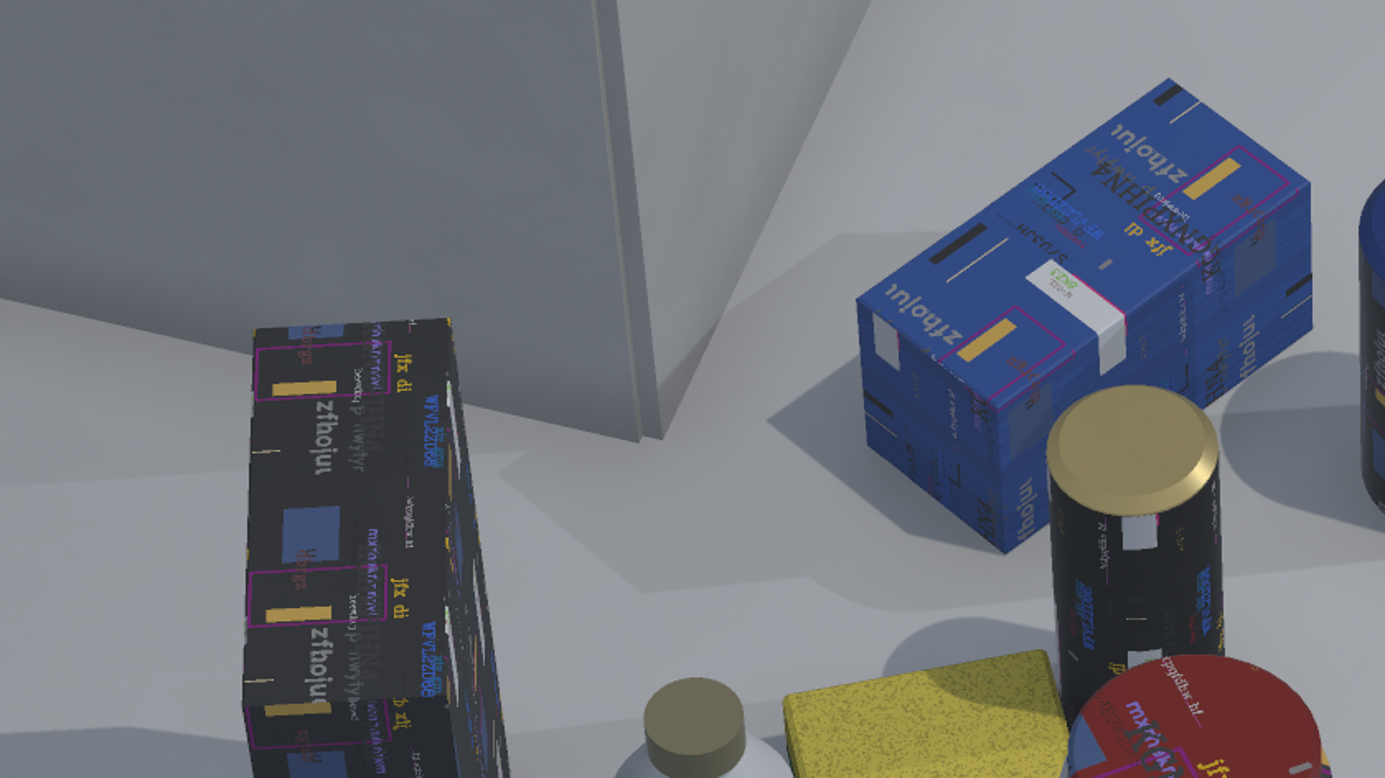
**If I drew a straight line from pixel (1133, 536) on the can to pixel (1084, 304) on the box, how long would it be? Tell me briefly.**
roughly 0.15 m

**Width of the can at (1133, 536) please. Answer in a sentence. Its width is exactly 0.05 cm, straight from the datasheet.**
0.05 cm can't be right. It looks like about 0.05 m.

